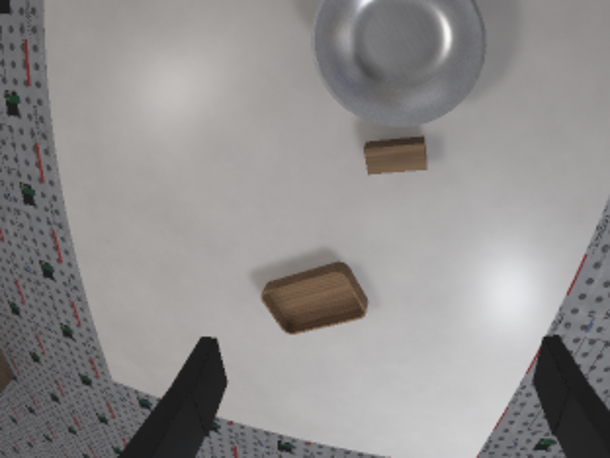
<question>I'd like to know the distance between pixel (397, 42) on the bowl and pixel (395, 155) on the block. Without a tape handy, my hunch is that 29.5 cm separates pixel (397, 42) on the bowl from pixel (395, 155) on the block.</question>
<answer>I get 9.3 cm.</answer>
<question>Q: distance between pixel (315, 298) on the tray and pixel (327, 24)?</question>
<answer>It's about 28.3 cm.</answer>
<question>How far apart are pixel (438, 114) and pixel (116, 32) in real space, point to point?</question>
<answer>Close to 30.8 cm.</answer>
